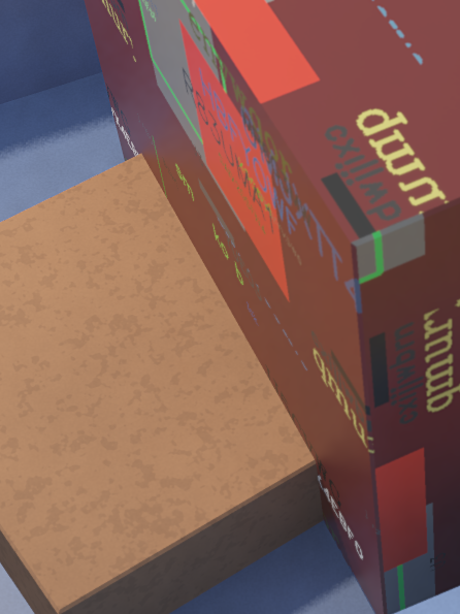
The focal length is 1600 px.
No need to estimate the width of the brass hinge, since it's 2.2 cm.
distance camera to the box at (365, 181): 31.3 cm
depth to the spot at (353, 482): 39.5 cm
